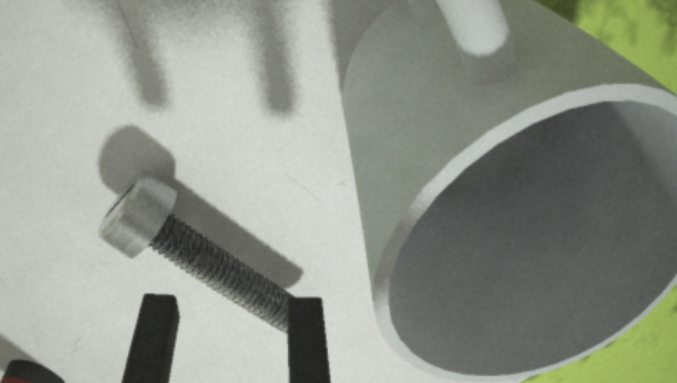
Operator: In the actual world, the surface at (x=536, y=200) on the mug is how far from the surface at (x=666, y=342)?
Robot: approximately 229mm
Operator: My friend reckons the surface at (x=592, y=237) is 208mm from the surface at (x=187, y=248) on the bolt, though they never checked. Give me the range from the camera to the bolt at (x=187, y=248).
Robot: approximately 167mm
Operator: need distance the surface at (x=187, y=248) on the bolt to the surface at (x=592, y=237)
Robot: approximately 136mm
